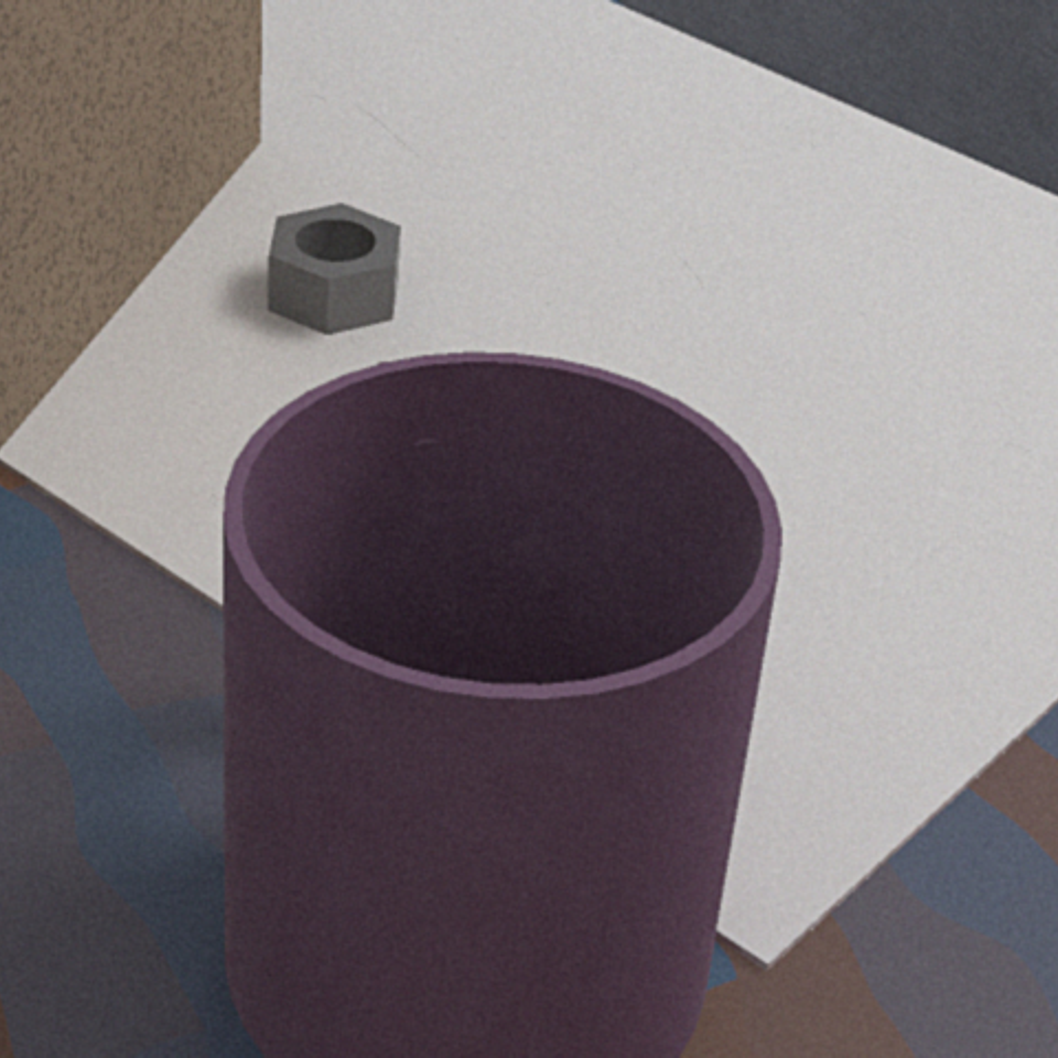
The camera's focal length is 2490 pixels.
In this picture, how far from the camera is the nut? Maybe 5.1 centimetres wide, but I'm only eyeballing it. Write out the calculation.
Physical span ≈ 3.2 cm
Edge pixels: (270, 268), (397, 268)
Span in the image = 397 − 270 = 127 px
Distance = focal length × physical span ÷ span in the image = 2490 × 3.2 ÷ 127 = 62.7 cm
